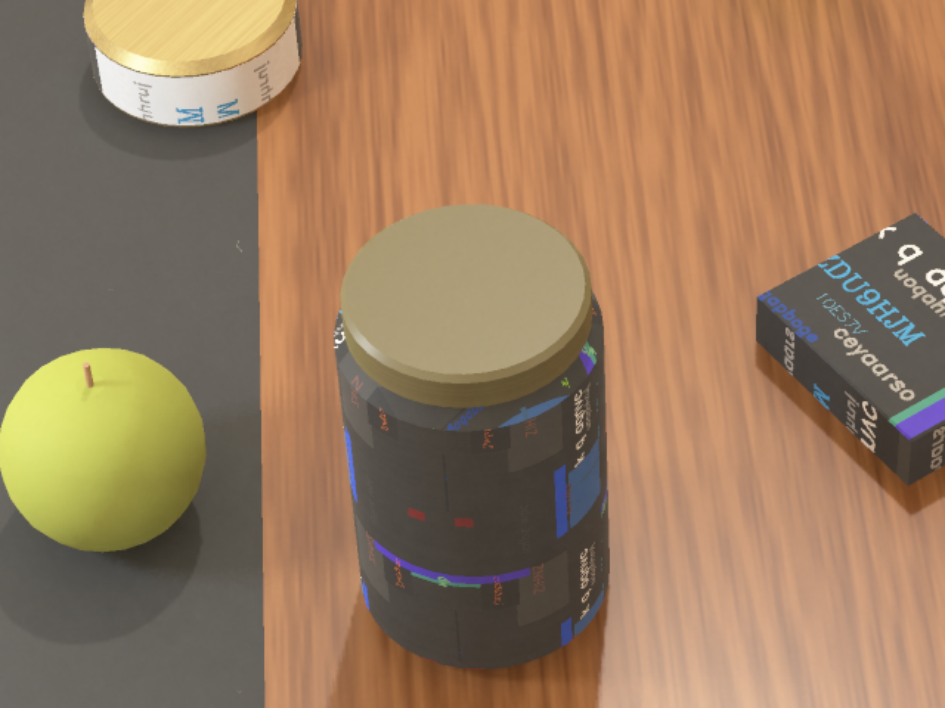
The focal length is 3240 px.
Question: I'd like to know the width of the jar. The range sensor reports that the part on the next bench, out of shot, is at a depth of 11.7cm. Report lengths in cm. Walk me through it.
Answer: Distance from the camera ≈ 104.3 cm
Endpoints: (345, 448), (605, 424)
Size in pixels = sqrt((605 - 345)^2 + (448 - 424)^2) = 261 px
True size = distance from the camera * size in pixels / focal length = 104.3 * 261 / 3240 = 8.4 cm
